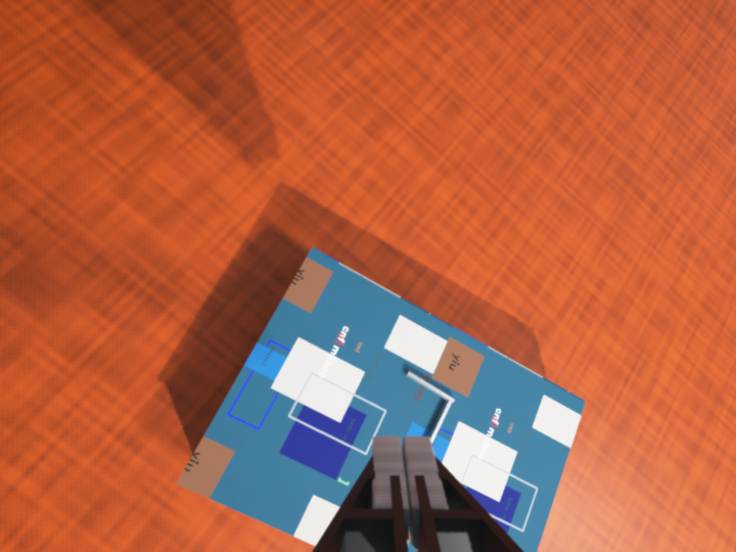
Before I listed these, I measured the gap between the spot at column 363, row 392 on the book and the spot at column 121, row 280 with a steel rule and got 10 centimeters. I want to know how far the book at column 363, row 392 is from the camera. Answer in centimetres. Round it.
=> roughly 14 centimeters
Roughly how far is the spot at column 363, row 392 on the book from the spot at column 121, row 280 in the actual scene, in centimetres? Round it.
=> 10 centimeters
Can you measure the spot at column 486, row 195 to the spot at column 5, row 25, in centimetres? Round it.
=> roughly 21 centimeters
